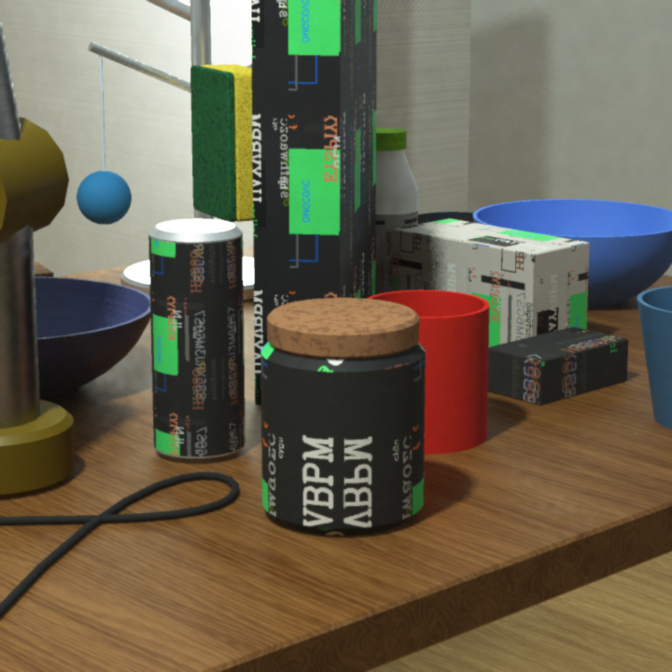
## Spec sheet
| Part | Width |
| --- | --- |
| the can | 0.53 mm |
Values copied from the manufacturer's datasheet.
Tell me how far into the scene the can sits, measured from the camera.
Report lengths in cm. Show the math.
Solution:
0.53 mm can't be right, so I'll go by the picture.
Physical span ≈ 5.2 cm
Opposite edges: (152, 342), (244, 339)
Apparent span = √((244 - 152)² + (342 - 339)²) = 92 px
Focal length ≈ 1820 px
Distance = focal length × physical span / apparent span = 1820 × 5.2 / 92 = 102.9 cm
